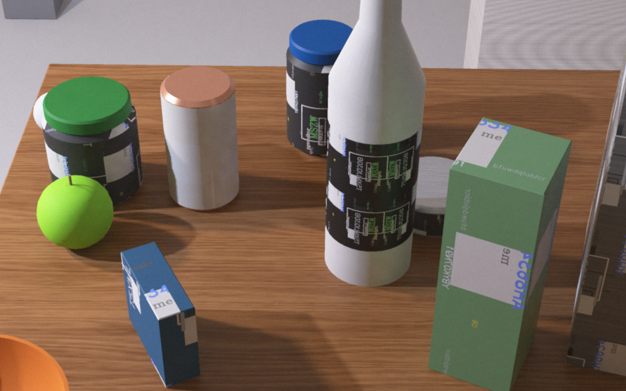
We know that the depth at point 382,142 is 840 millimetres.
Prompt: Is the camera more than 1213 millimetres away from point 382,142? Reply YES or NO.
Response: NO

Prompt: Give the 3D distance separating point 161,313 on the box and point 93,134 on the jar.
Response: 232 millimetres

